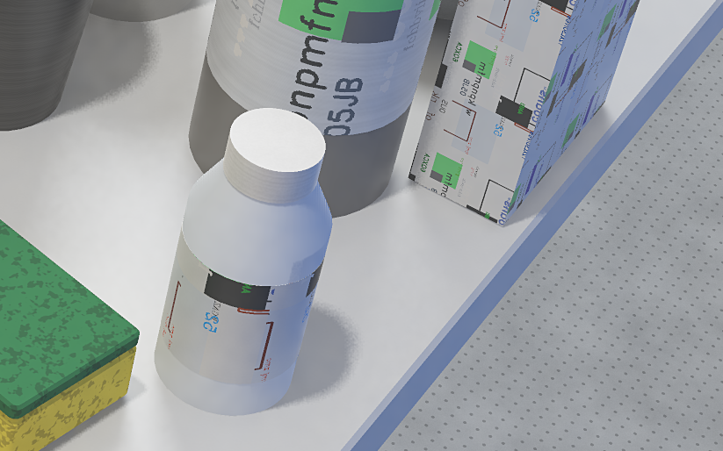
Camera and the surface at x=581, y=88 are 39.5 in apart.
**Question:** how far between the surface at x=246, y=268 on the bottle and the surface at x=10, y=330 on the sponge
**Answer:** 3.1 in

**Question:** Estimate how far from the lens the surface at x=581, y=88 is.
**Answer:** 39.5 in

